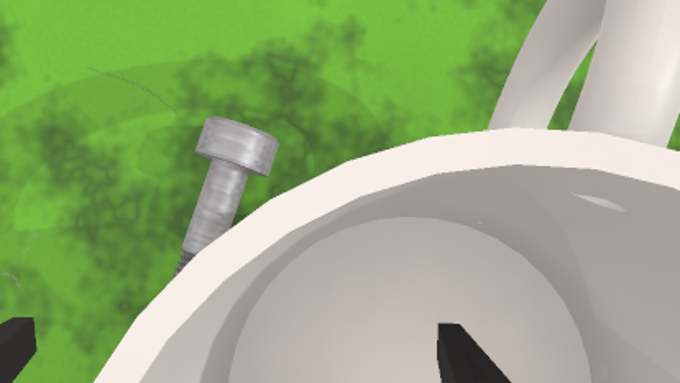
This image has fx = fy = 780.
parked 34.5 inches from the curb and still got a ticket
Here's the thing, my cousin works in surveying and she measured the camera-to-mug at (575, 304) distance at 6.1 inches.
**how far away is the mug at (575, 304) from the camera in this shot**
Relative to the camera, the mug at (575, 304) sits at a depth of 6.1 inches.

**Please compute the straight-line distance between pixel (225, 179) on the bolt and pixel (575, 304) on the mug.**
The vector from pixel (225, 179) on the bolt to pixel (575, 304) on the mug has a length of 2.9 inches.

